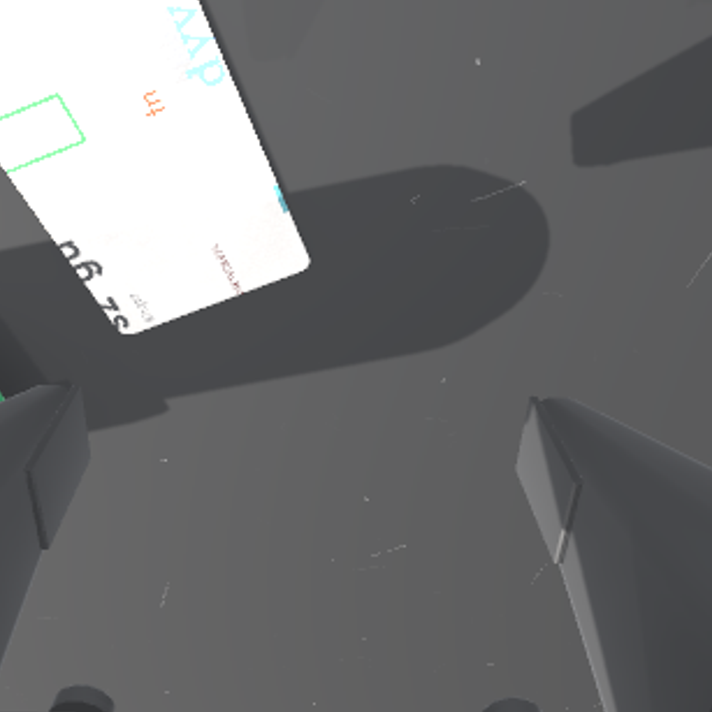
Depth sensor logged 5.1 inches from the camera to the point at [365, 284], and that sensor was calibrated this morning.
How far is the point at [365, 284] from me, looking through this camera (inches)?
5.1 inches
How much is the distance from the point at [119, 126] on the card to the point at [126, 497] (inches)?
3.7 inches
